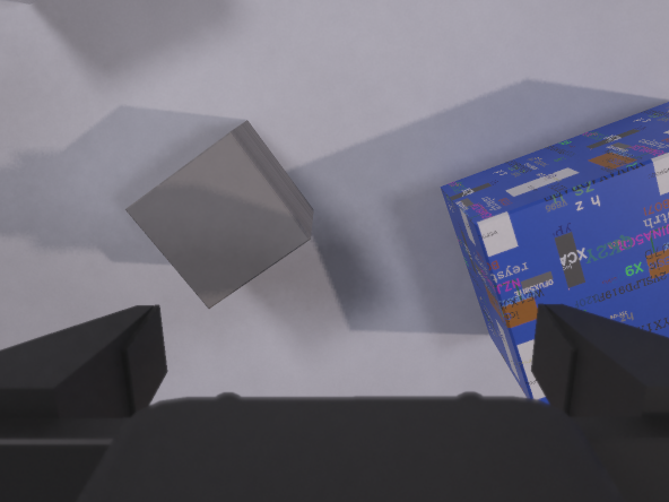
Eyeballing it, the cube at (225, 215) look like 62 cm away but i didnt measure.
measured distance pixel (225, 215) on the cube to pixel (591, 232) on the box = 10.8 cm
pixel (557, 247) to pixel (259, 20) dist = 12.3 cm
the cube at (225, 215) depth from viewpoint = 18 cm
